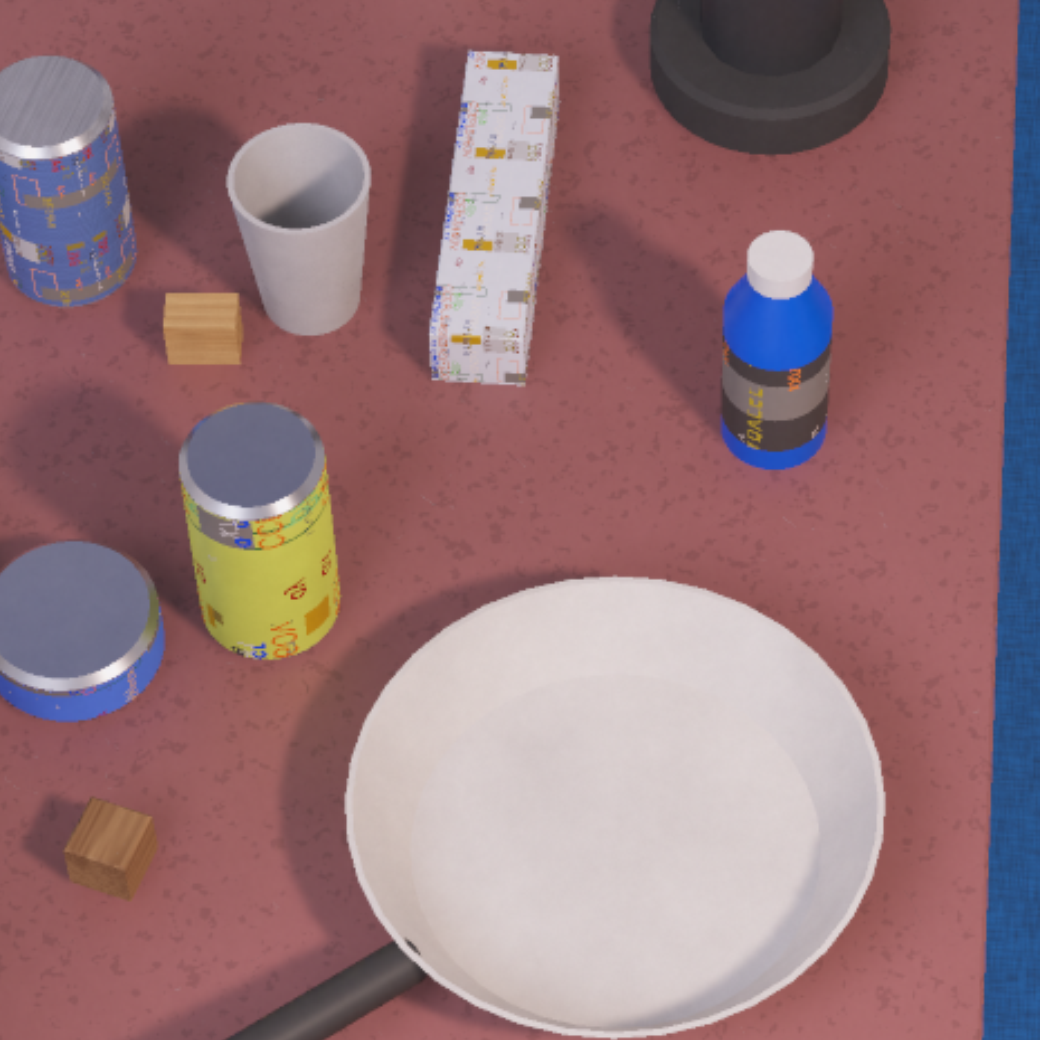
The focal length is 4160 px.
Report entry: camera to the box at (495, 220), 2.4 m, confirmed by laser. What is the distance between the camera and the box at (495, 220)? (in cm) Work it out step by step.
Depth ≈ 240.0 cm (as stated)
So the depth is 240.0 cm.
